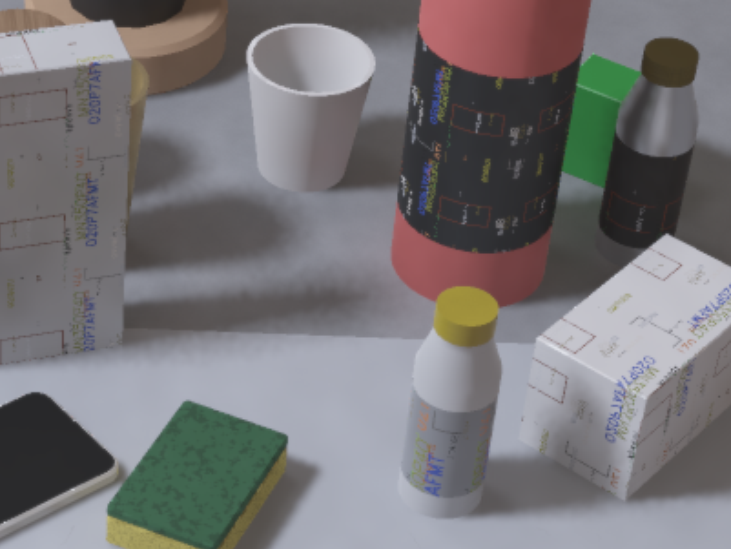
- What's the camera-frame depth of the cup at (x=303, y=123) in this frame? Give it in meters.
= 1.403
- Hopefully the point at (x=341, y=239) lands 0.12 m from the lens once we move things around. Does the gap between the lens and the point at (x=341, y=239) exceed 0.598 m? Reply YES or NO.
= YES
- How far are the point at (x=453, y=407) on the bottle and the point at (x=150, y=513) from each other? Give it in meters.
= 0.155
